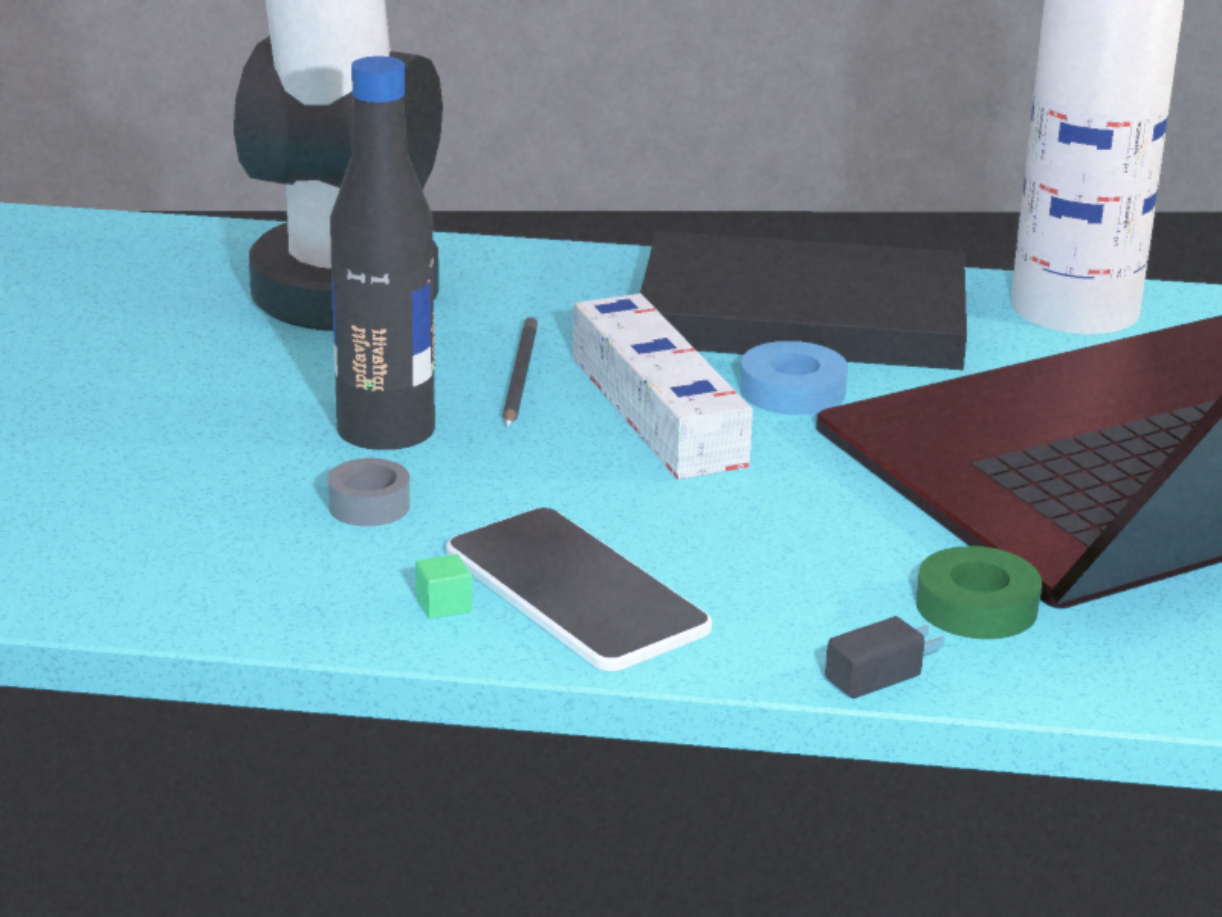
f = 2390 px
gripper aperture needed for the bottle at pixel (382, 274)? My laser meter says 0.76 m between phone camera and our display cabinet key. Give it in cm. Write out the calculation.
Distance ≈ 139.0 cm
Endpoints: (332, 254), (433, 252)
Size in pixels = √((433 − 332)² + (254 − 252)²) = 101 px
Actual size = distance × size in pixels / focal length = 139.0 × 101 / 2390 = 5.9 cm
